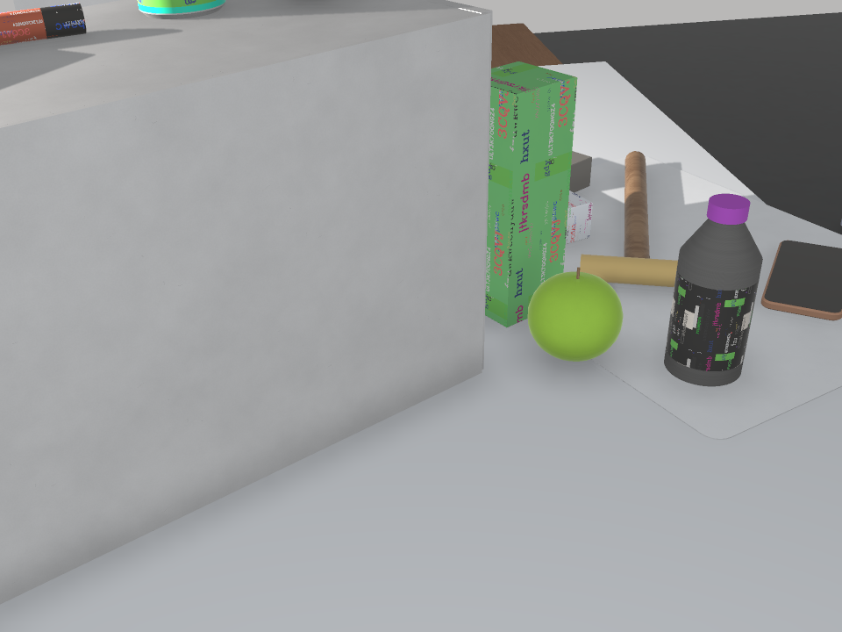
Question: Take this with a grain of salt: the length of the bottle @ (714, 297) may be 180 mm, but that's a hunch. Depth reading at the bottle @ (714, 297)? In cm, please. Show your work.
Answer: True size: about 15.9 cm
Edge pixels: (697, 385), (732, 194)
Apparent size = sqrt((732 - 697)^2 + (385 - 194)^2) = 194 px
Focal length: about 940 px
Depth = focal length * true size / apparent size = 940 * 15.9 / 194 = 77.0 cm
